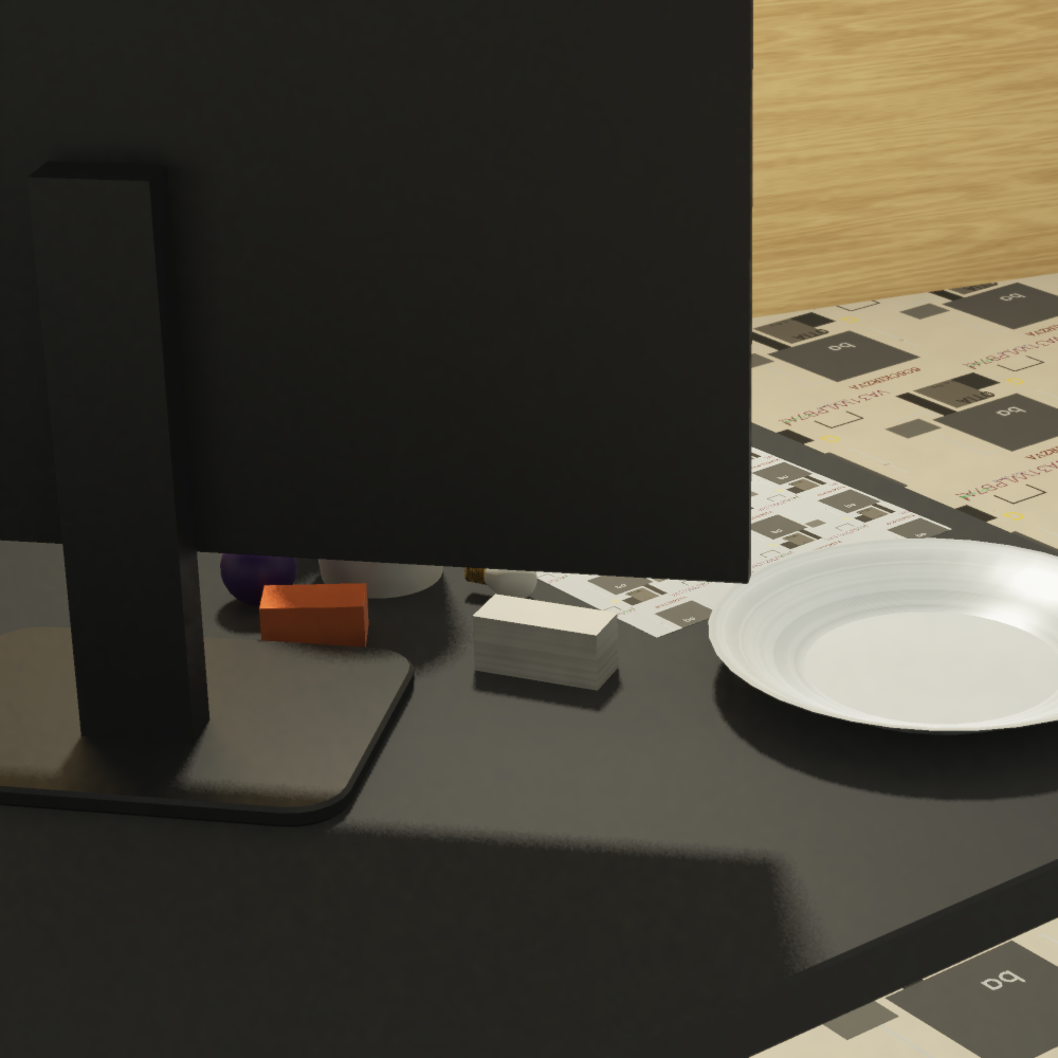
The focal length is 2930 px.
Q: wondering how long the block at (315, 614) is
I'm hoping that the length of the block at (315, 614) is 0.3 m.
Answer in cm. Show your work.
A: Distance ≈ 146.6 cm
Edges: (259, 615), (367, 615)
Size in the image = 367 − 259 = 108 px
True size = distance × size in the image ÷ focal length = 146.6 × 108 ÷ 2930 = 5.4 cm
